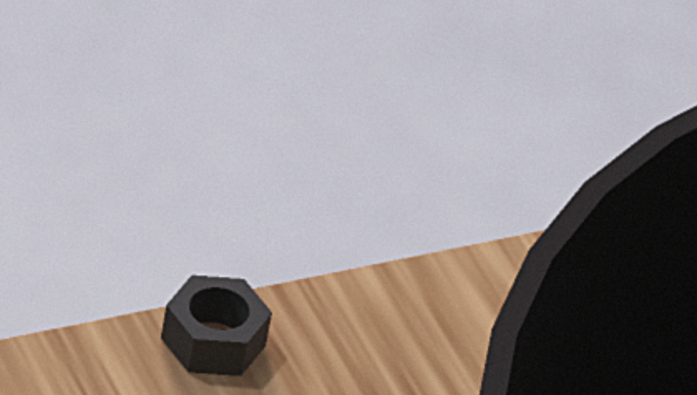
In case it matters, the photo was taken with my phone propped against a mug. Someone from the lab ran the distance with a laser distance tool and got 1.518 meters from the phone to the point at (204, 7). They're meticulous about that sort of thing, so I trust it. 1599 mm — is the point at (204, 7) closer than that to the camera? Yes.
